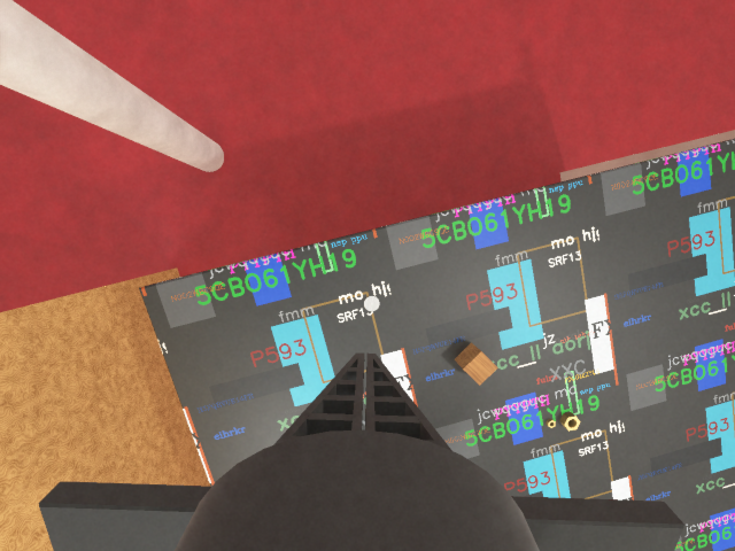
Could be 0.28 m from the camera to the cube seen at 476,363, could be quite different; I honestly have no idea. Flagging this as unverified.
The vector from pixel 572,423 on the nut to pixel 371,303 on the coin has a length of 0.319 m.
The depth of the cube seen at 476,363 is 0.398 m.
